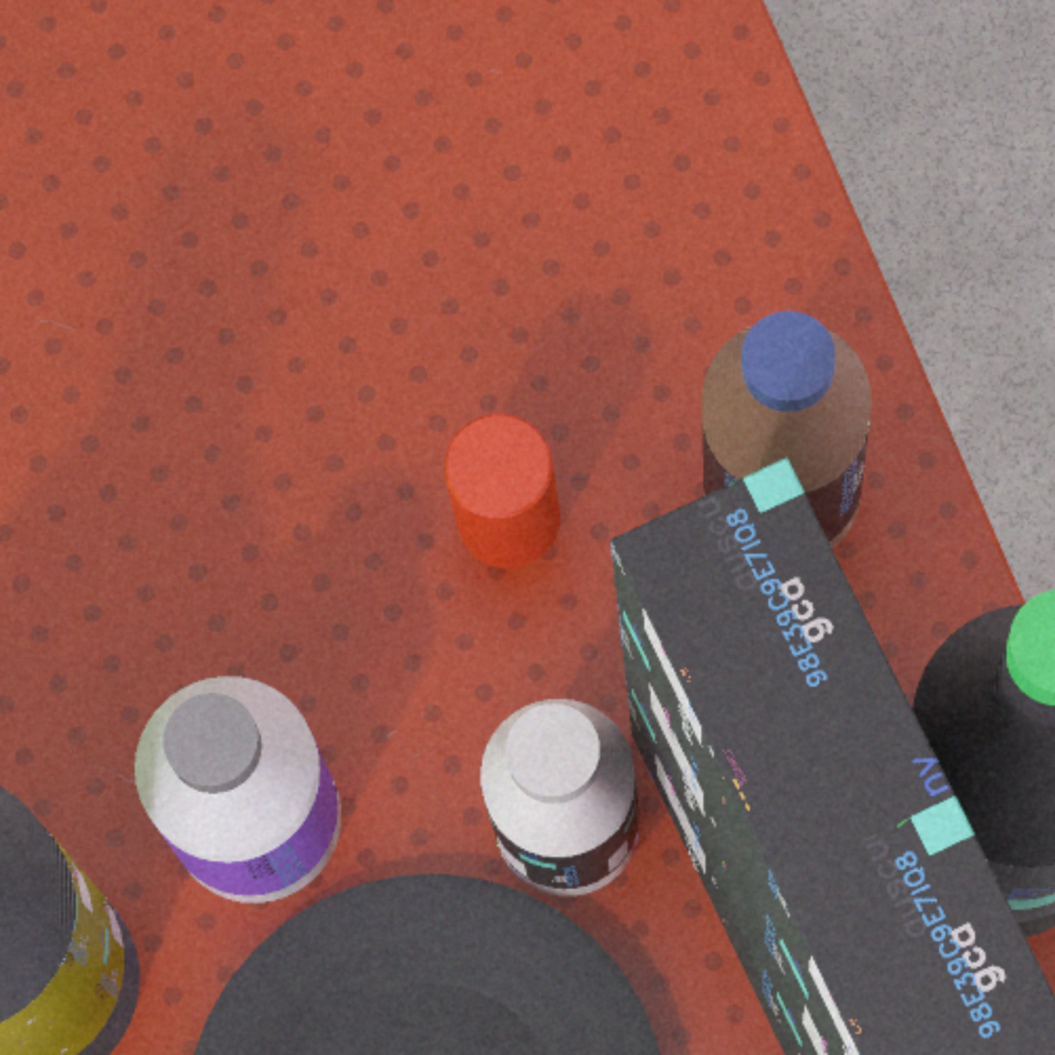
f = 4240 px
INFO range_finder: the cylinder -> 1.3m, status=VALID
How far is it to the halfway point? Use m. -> 0.65m
